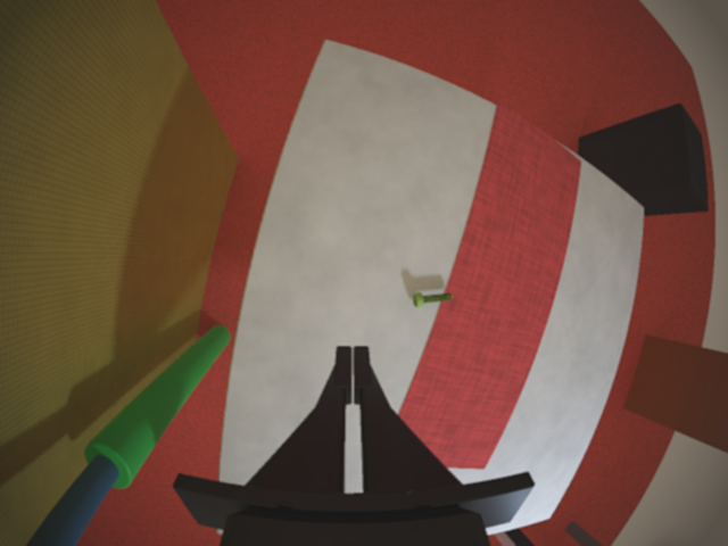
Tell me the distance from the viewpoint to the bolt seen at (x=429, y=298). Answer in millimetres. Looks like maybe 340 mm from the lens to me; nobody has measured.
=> ~391 mm
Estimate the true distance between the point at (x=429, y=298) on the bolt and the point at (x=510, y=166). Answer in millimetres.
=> ~241 mm
